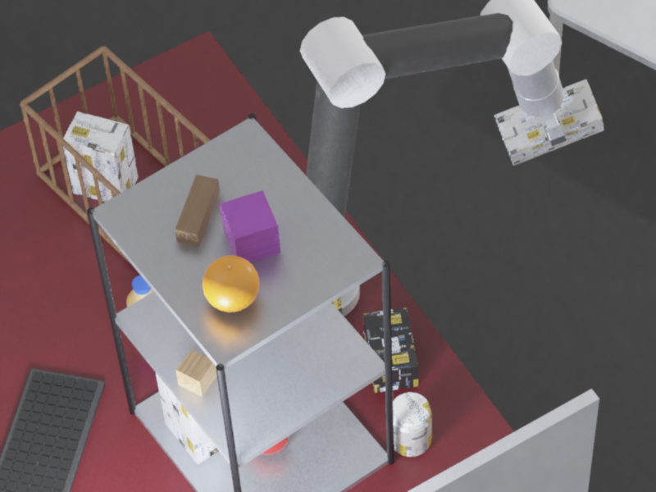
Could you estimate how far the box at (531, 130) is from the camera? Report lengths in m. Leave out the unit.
3.74

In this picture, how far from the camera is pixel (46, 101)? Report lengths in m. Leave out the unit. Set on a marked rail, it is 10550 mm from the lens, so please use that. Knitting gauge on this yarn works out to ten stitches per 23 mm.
10.55

